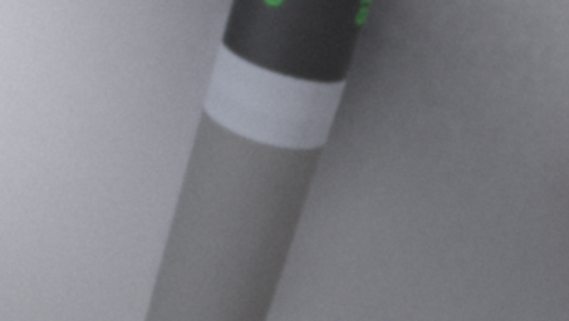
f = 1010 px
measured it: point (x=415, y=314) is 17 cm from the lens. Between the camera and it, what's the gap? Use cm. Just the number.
17

